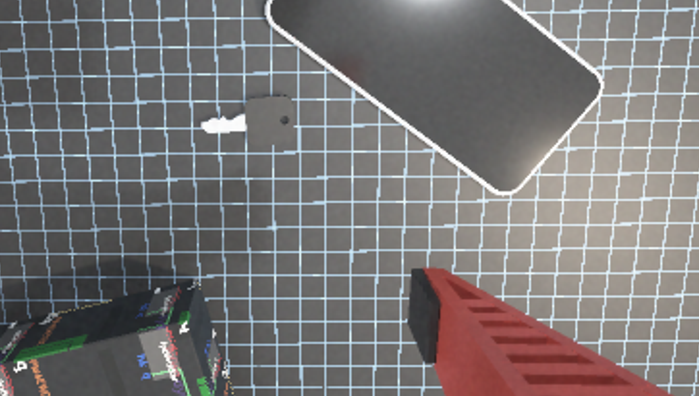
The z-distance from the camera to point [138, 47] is 28 cm.
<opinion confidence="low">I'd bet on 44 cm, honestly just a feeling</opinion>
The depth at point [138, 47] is 28 cm.
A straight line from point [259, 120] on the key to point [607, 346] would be 21 cm long.
